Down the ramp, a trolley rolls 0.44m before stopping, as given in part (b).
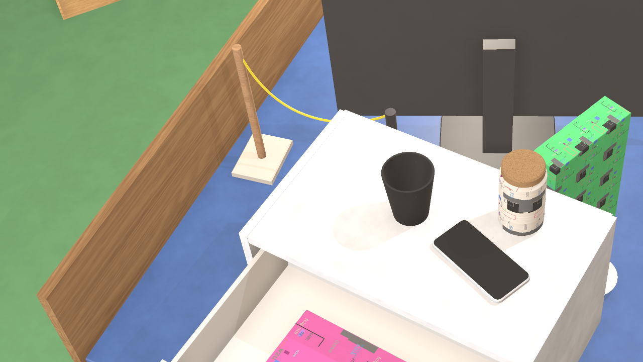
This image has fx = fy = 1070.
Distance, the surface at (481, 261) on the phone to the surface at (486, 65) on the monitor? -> 0.45m
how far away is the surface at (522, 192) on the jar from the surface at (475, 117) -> 0.63m
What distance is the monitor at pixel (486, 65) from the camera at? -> 1.87m
